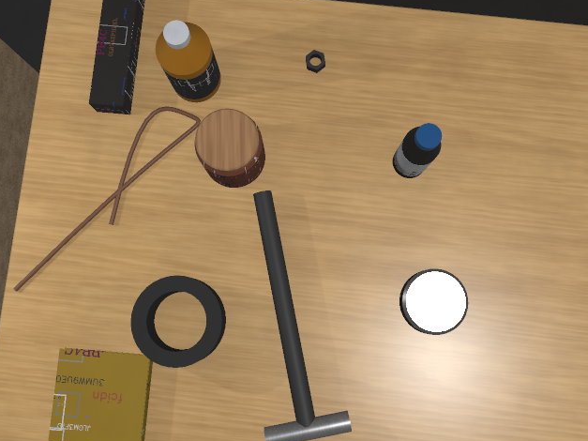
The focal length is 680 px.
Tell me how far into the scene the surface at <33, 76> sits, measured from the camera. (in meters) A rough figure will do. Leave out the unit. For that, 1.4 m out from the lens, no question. 1.4
